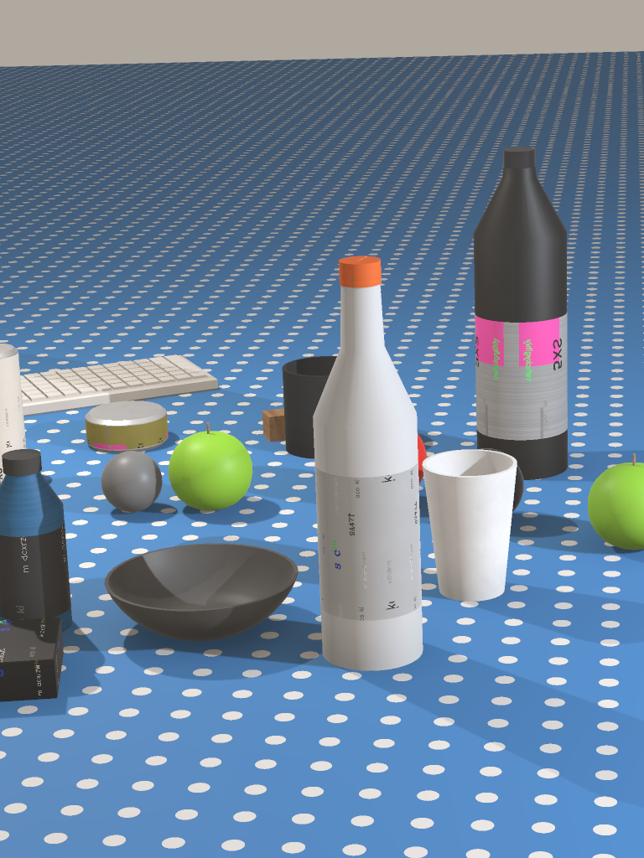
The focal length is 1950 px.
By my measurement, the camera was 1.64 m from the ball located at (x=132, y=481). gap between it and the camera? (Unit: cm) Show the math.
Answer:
Depth = 164.0 cm, as given
So the depth is 164.0 cm.
